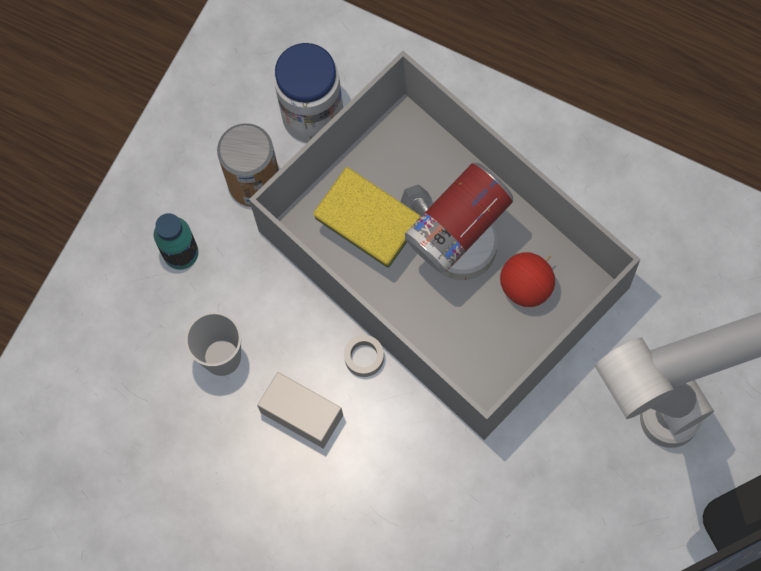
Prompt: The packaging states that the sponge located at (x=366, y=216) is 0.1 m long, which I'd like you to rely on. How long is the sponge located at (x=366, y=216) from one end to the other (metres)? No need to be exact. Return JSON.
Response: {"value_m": 0.1}

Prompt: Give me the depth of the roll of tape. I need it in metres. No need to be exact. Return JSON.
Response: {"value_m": 1.9}

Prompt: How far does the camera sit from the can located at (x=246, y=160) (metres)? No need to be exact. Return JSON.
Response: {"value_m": 1.9}

